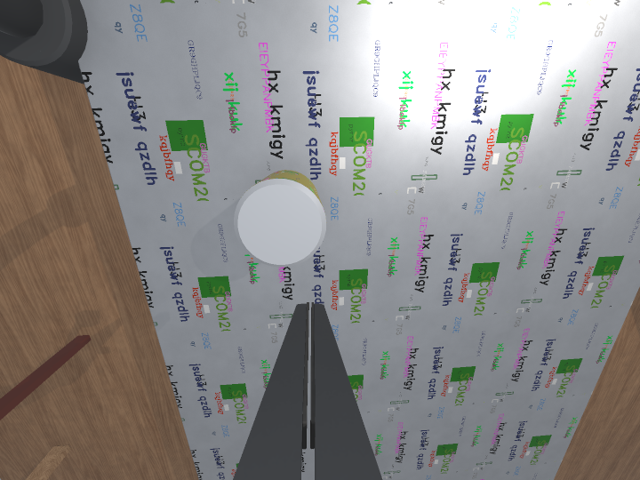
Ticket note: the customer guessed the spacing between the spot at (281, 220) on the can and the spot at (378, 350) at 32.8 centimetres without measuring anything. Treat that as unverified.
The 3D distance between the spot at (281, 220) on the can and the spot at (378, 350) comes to 29.1 centimetres.
